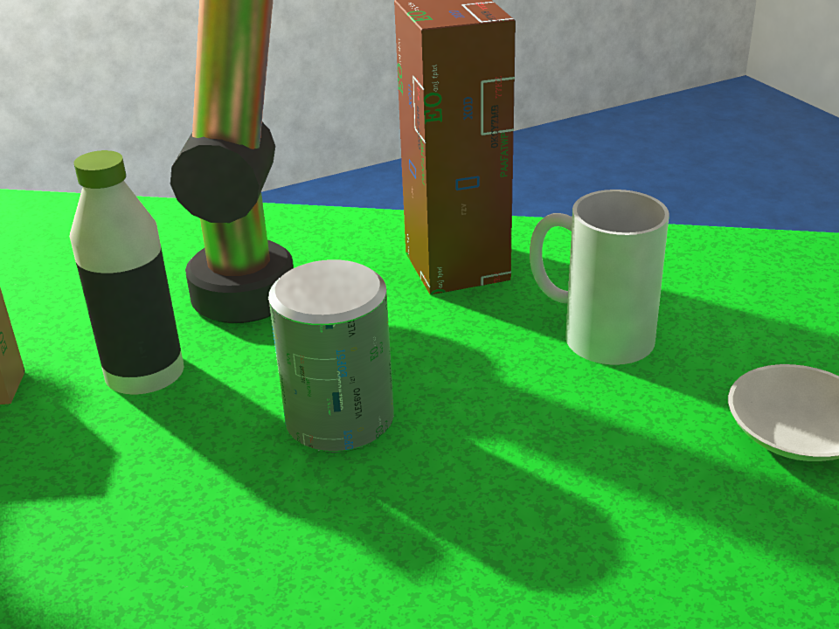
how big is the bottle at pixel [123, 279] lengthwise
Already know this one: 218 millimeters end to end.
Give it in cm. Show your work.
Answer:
Physical size ≈ 21.8 cm (your figure)
So the length is 21.8 cm.
